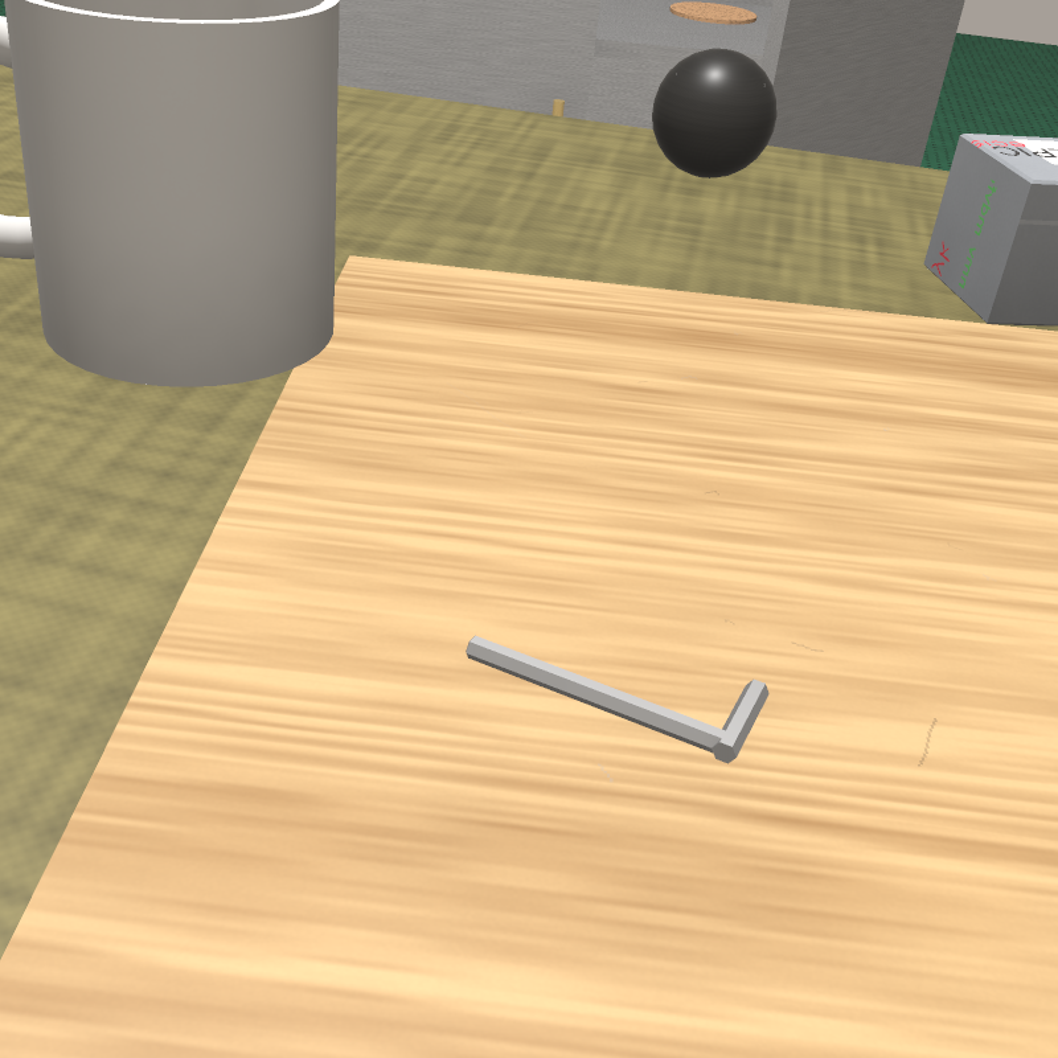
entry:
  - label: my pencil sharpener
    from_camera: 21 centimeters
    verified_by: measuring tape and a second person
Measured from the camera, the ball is 42 centimeters away.
